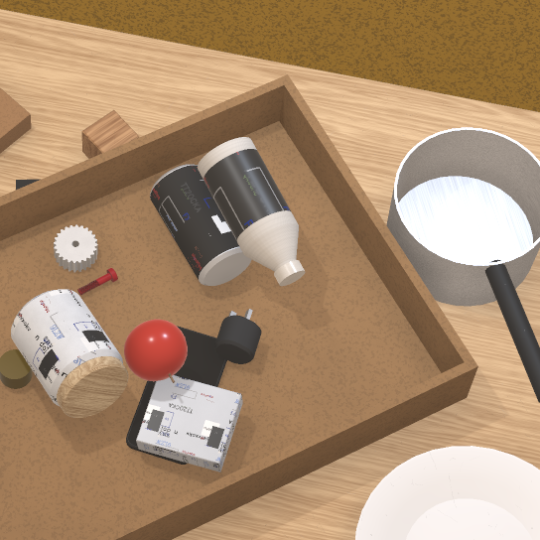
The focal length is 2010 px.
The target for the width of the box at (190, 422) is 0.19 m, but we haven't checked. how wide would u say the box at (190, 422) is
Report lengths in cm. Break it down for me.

Depth ≈ 204.0 cm
Edges: (146, 409), (232, 433)
Apparent size = √((232 − 146)² + (433 − 409)²) = 89 px
Actual size = depth × apparent size ÷ focal length = 204.0 × 89 ÷ 2010 = 9.0 cm
